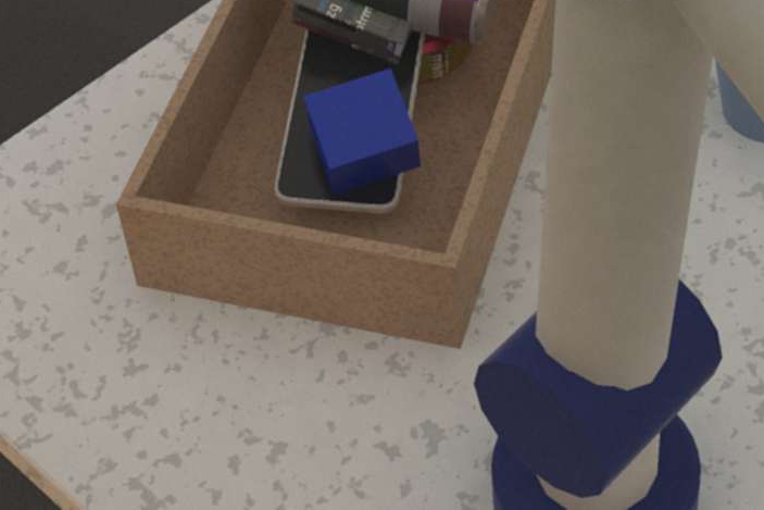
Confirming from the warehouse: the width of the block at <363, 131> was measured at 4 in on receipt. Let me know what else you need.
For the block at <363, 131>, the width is 4 in.
